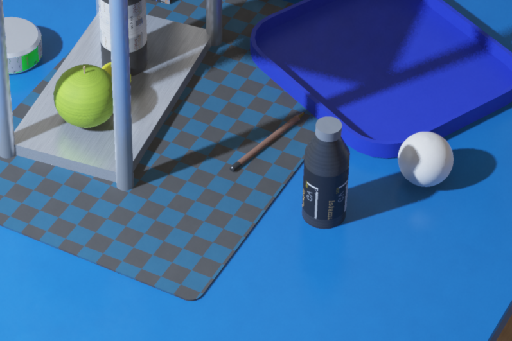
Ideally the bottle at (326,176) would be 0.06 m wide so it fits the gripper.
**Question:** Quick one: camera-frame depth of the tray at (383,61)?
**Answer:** Its depth is about 2.45 m.

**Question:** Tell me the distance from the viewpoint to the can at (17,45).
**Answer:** 2.43 m.

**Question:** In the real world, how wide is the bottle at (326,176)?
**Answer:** Probably around 0.05 m.

